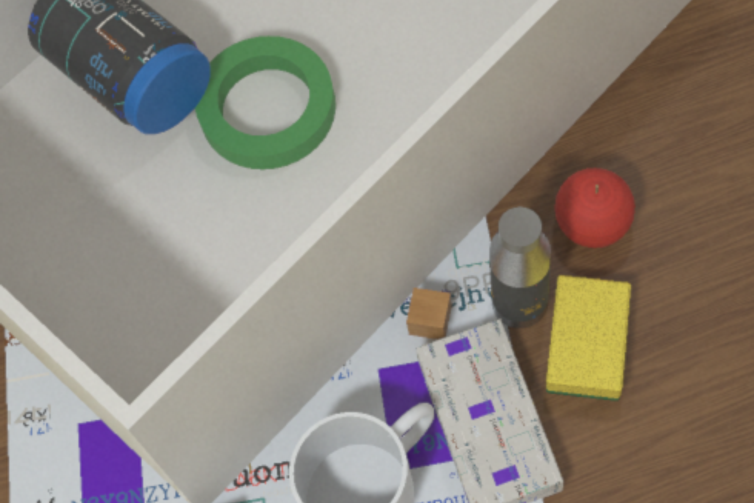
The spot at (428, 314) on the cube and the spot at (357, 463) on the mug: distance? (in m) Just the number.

0.122

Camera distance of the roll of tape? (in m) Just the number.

1.159

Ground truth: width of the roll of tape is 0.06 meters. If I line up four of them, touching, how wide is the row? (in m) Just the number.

0.24

